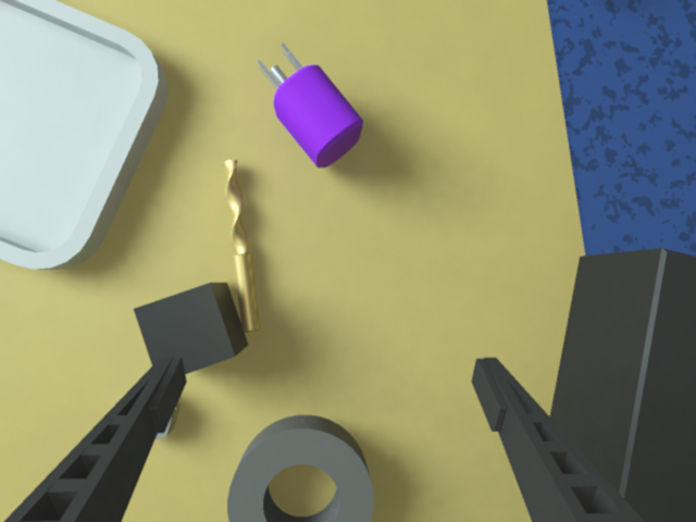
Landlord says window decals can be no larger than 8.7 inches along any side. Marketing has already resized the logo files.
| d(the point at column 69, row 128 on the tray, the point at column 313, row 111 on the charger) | 4.6 inches |
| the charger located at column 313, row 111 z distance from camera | 6.7 inches |
